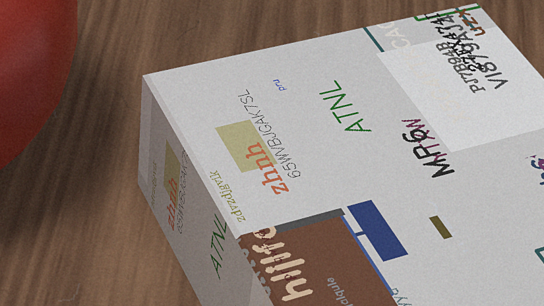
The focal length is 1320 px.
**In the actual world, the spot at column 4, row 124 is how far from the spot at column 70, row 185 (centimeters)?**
3.5 centimeters.

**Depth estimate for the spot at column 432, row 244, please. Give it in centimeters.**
21.2 centimeters.

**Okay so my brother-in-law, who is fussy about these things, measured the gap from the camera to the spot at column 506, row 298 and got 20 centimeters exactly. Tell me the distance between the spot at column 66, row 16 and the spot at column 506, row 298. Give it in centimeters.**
8.6 centimeters.

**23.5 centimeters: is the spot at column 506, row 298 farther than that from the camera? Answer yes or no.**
No.

